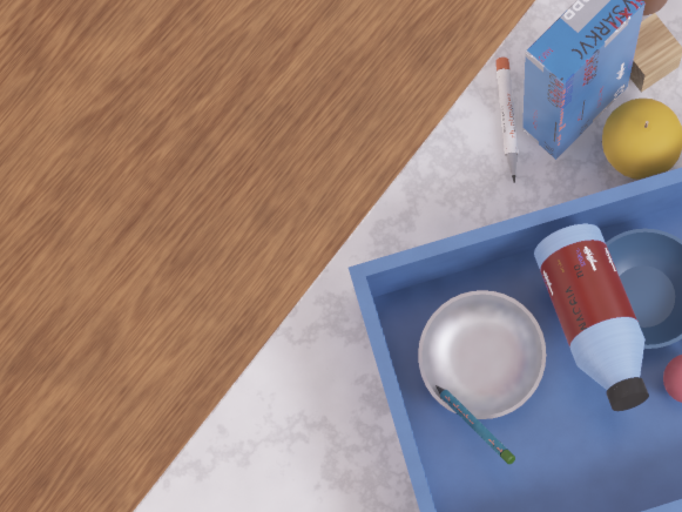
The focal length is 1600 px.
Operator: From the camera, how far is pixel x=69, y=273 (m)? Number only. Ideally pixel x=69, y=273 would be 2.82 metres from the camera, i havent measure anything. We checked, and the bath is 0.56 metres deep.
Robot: 2.32
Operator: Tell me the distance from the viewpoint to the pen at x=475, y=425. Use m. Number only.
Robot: 1.23
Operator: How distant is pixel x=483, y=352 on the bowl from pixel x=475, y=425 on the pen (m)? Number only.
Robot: 0.07
